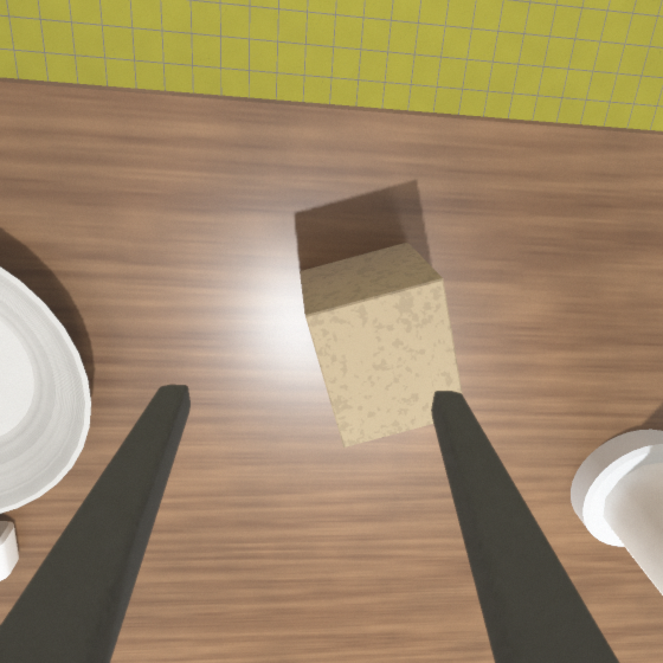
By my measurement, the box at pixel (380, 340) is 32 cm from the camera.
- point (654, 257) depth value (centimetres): 42
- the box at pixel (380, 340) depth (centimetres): 32
